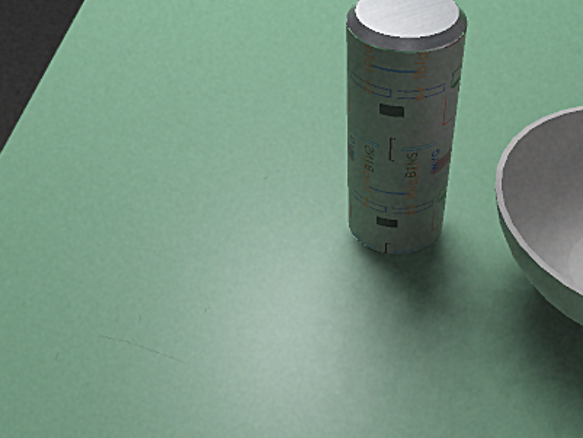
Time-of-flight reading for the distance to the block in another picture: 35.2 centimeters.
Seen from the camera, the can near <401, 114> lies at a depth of 30.8 centimeters.
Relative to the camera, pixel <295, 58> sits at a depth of 52.3 centimeters.
